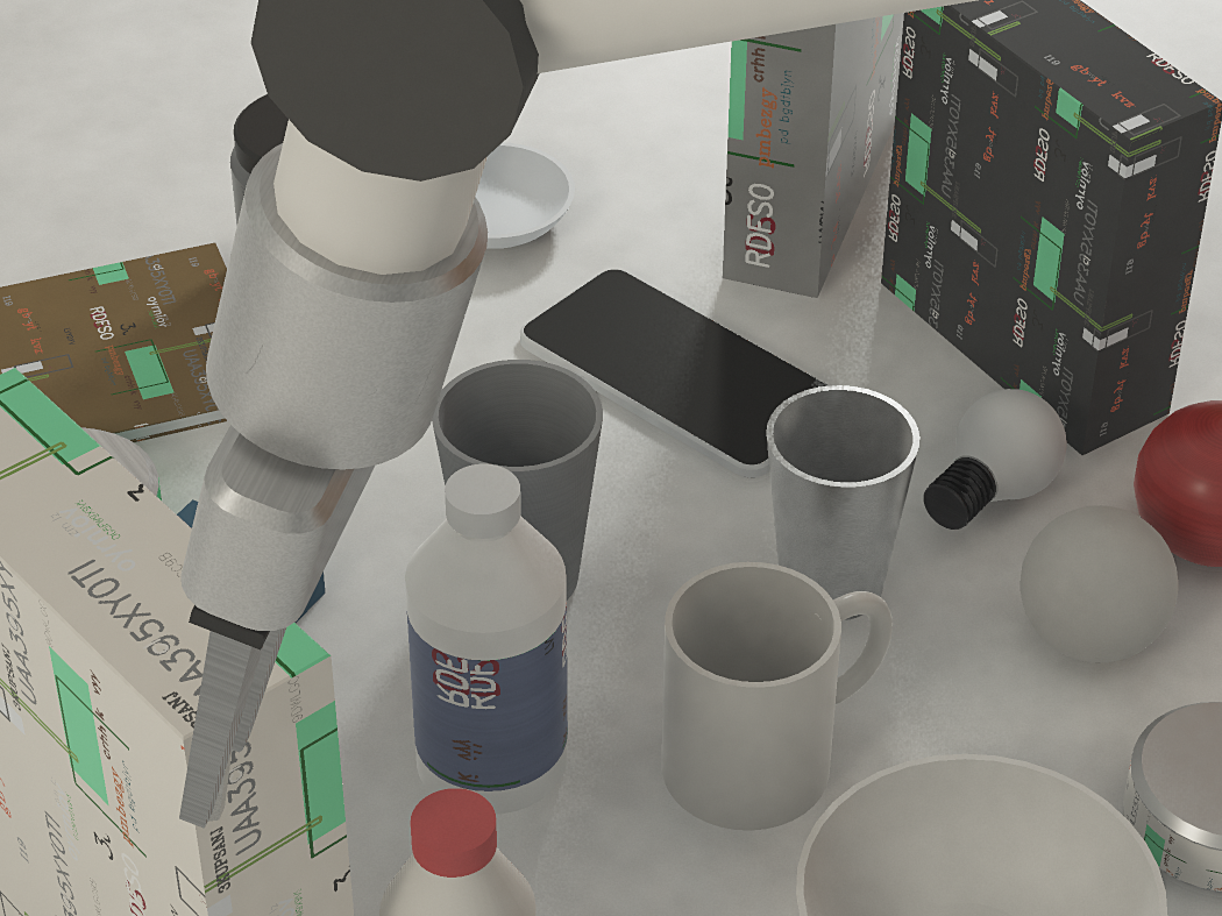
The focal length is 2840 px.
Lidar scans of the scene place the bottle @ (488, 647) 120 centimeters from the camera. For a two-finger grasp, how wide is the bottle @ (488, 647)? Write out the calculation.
Depth = 120.0 cm (given)
Edge pixels: (408, 643), (566, 635)
Span in the image = sqrt((566 - 408)^2 + (643 - 635)^2) = 158 px
Physical span = depth * span in the image / focal length = 120.0 * 158 / 2840 = 6.7 cm
